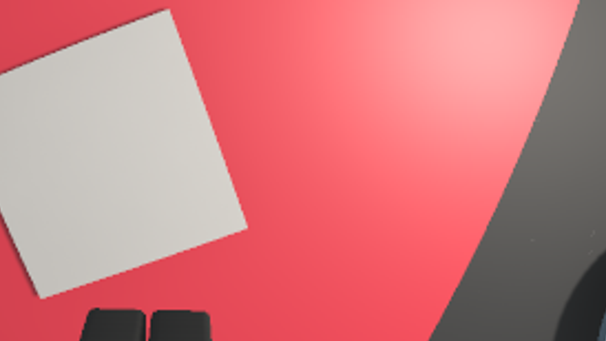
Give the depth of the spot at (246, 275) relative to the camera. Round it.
30 centimeters
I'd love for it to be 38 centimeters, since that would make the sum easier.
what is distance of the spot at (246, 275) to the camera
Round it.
30 centimeters
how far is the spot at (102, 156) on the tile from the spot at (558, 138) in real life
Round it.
23 centimeters
